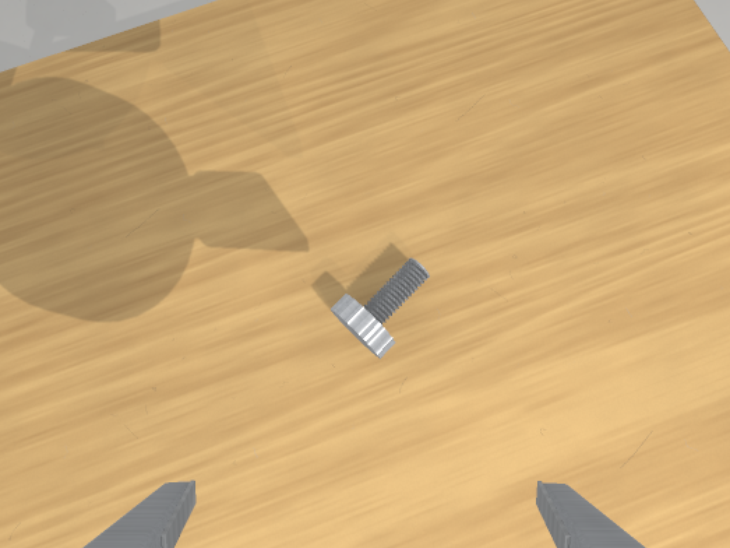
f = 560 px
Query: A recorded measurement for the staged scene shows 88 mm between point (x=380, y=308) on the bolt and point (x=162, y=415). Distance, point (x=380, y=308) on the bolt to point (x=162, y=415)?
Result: 88 mm
